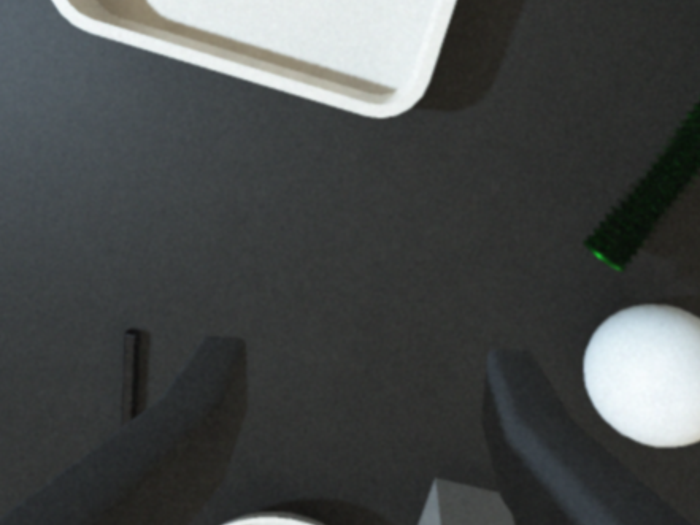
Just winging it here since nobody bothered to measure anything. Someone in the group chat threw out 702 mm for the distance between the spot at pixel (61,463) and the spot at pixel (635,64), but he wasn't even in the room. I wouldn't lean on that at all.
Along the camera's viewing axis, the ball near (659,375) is 240 mm out.
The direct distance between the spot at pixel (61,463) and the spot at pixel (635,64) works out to 327 mm.
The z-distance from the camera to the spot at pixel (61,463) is 334 mm.
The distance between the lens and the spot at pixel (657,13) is 237 mm.
